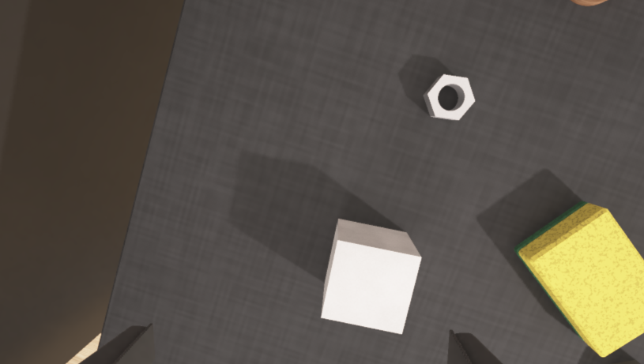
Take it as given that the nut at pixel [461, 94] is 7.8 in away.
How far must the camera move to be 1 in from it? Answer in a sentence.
That would be 6.8 in.
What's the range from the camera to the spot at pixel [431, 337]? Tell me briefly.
9 in.
